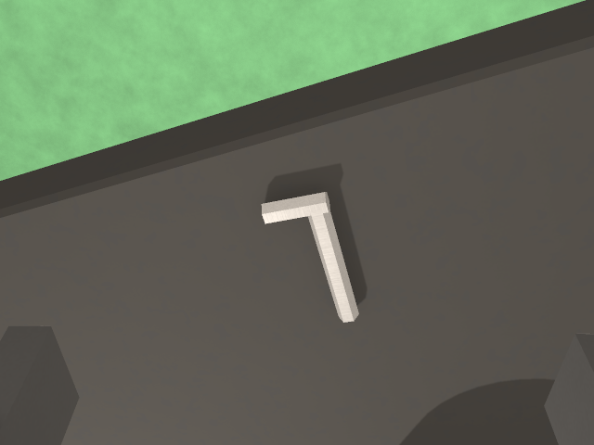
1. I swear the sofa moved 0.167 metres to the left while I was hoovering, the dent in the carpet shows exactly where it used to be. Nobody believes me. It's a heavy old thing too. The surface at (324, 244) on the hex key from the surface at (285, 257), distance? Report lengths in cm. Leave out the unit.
1.6
